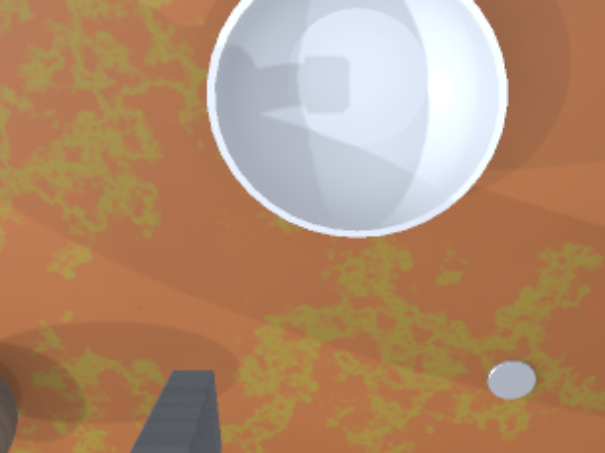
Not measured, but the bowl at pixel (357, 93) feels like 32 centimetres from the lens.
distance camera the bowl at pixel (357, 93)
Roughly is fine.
Roughly 26 centimetres
